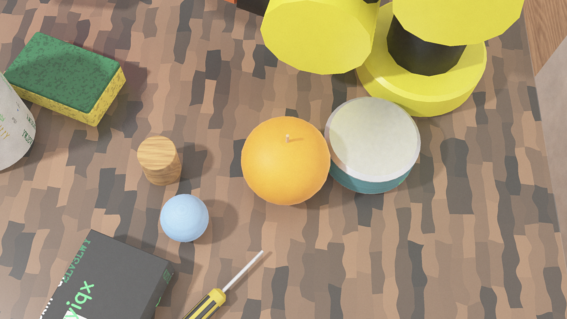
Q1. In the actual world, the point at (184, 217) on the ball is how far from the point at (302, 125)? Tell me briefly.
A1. About 121 mm.

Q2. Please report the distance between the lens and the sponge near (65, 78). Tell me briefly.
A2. Roughly 506 mm from the viewpoint.

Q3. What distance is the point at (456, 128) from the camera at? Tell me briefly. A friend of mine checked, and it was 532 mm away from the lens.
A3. 532 mm.

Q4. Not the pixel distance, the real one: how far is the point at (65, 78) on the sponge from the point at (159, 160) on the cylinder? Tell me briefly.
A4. It comes to 125 mm.

